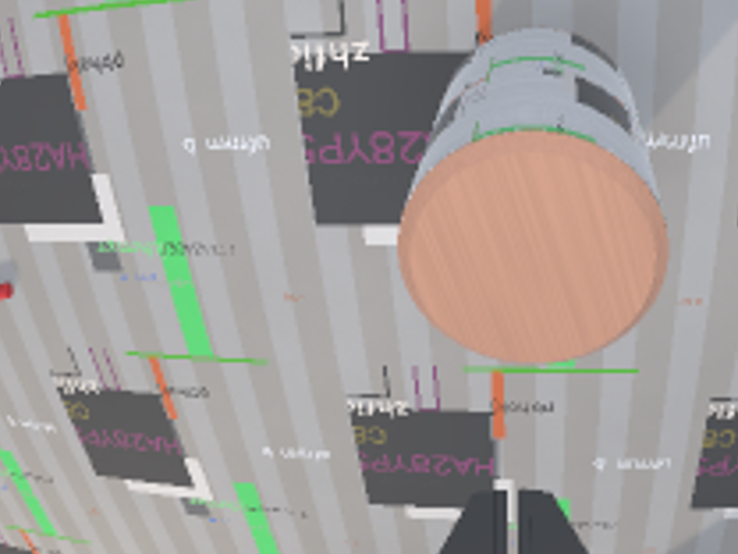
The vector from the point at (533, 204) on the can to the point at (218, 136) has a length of 176 millimeters.
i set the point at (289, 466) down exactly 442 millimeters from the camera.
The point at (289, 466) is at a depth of 442 millimeters.
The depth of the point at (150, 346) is 412 millimeters.
